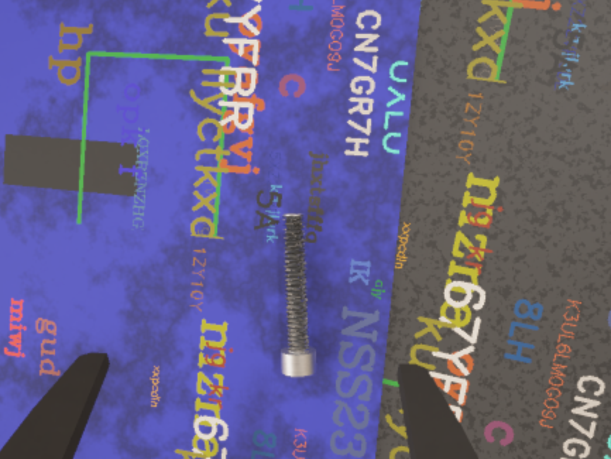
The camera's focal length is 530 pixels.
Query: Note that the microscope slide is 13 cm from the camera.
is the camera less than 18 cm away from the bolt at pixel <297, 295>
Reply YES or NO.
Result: NO
